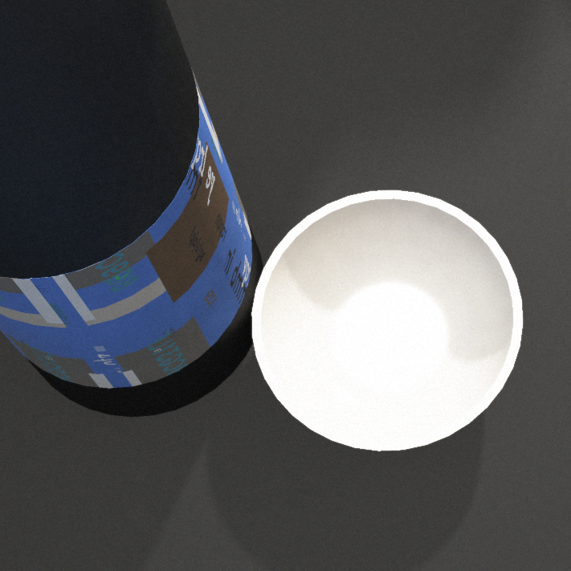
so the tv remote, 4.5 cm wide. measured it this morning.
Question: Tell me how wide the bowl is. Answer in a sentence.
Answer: It's about 8.9 cm across.

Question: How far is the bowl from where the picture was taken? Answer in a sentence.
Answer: I'd say 63.8 cm.

